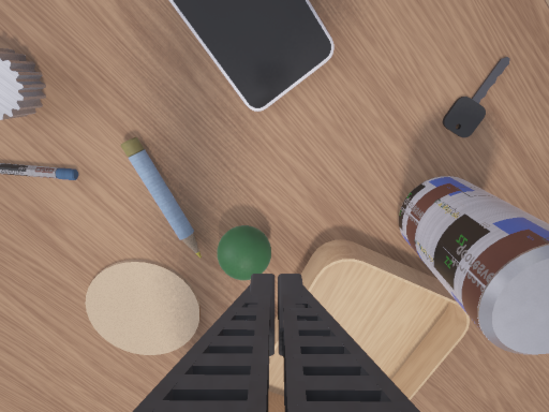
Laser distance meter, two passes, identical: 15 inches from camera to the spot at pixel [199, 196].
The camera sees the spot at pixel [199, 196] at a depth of 15 inches.
